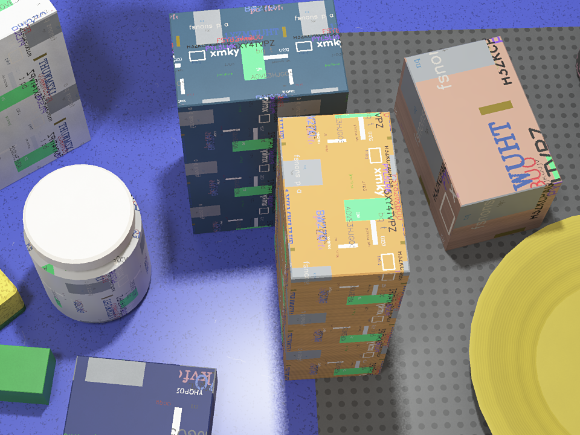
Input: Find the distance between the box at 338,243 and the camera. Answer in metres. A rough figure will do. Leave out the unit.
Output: 0.62
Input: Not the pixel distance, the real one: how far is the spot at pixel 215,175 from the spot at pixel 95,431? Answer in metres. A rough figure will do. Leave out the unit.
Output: 0.17
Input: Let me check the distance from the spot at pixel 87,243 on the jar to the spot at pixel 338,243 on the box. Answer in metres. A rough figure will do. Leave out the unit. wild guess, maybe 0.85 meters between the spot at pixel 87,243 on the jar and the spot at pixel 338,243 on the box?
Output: 0.16
